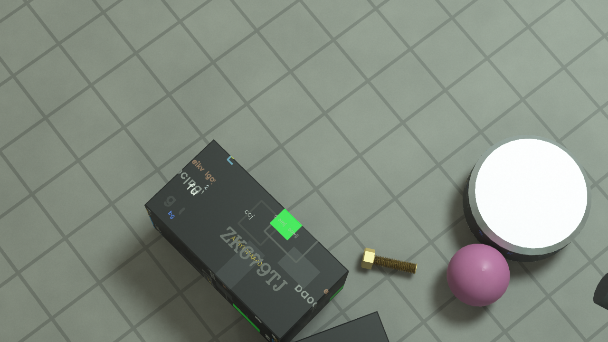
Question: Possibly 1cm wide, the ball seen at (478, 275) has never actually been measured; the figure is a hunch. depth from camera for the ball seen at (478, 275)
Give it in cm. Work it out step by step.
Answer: Real span ≈ 4.2 cm
Opposite edges: (446, 275), (509, 275)
Apparent span = 509 - 446 = 63 px
Focal length ≈ 1250 px
Depth = focal length × real span / apparent span = 1250 × 4.2 / 63 = 83.3 cm
